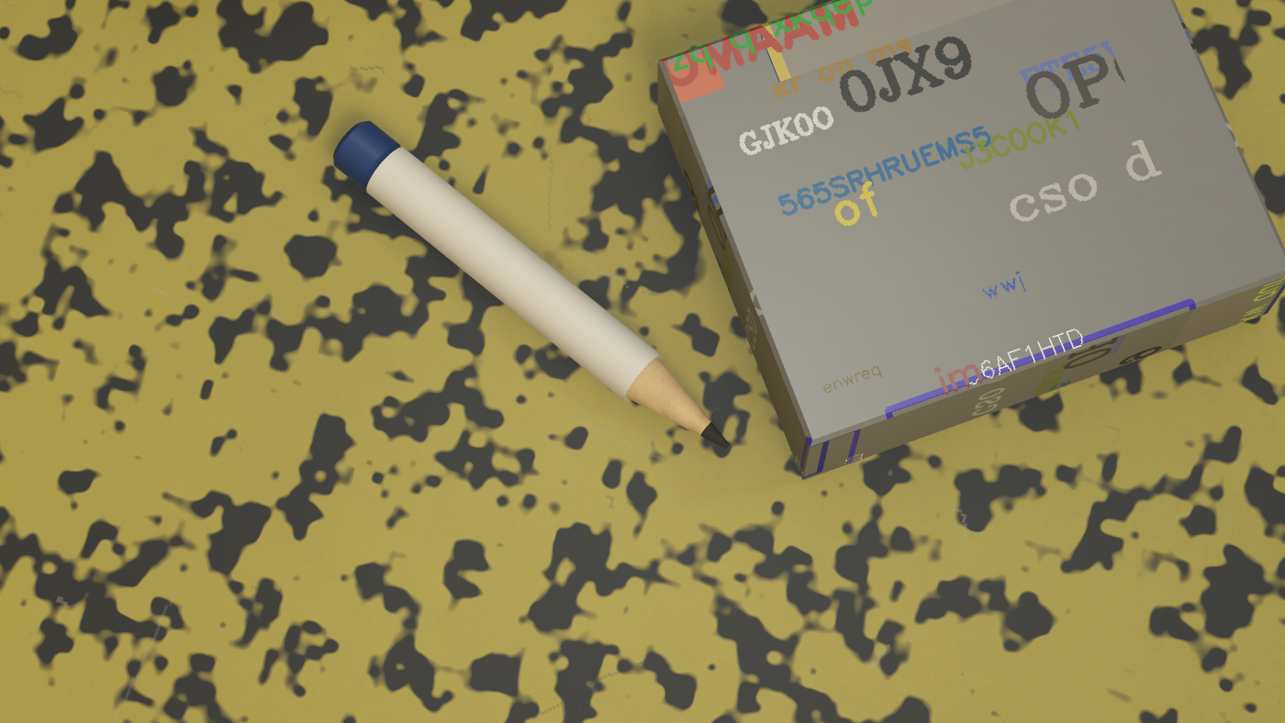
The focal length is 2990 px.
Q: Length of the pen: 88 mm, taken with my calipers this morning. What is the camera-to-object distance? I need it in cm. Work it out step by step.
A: Physical size ≈ 8.8 cm (given)
Endpoints: (343, 136), (727, 446)
Size in the image = √((727 − 343)² + (446 − 136)²) = 494 px
Distance = focal length × physical size ÷ size in the image = 2990 × 8.8 ÷ 494 = 53.3 cm
